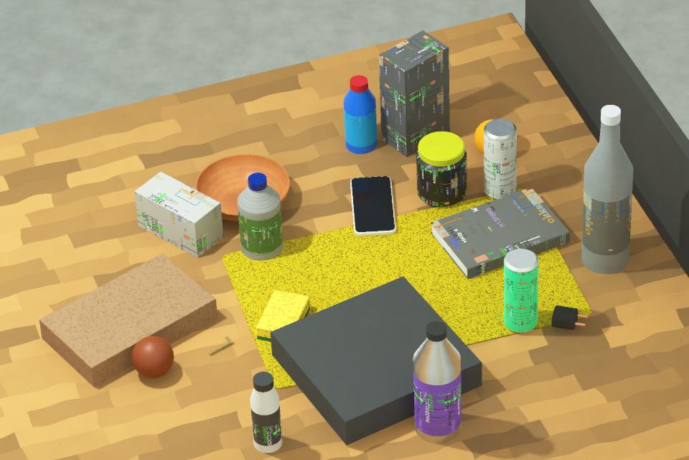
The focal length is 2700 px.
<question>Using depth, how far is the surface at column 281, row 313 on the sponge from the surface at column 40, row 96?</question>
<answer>Roughly 2.03 m</answer>
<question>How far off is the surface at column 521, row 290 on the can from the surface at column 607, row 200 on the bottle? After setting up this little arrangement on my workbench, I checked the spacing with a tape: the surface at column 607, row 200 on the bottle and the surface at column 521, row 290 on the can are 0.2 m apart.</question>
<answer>0.2 m</answer>
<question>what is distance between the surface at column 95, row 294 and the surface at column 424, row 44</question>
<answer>Roughly 0.68 m</answer>
